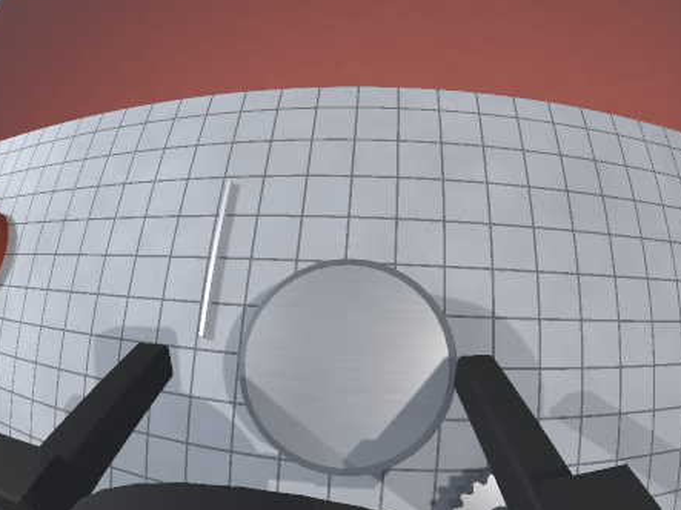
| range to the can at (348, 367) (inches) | 5.5 |
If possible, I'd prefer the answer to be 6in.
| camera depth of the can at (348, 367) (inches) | 5.5 |
